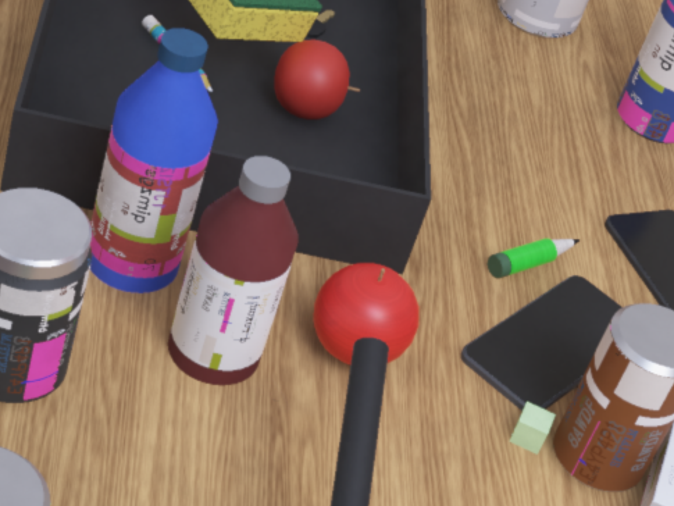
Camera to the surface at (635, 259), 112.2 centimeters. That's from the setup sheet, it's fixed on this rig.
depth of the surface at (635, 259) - 112.2 centimeters
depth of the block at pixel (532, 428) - 96.8 centimeters
